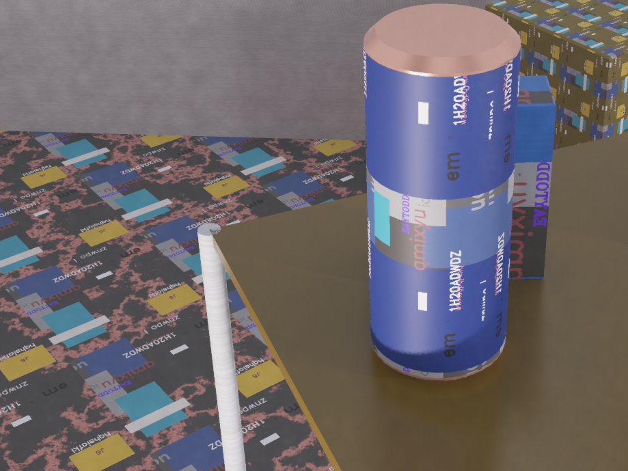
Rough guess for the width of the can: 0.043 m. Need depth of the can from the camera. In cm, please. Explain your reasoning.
Actual size: about 5.1 cm
Edge pixels: (367, 192), (512, 192)
Size in the image = 512 - 367 = 145 px
Focal length: about 1150 px
Depth = focal length * actual size / size in the image = 1150 * 5.1 / 145 = 40.4 cm
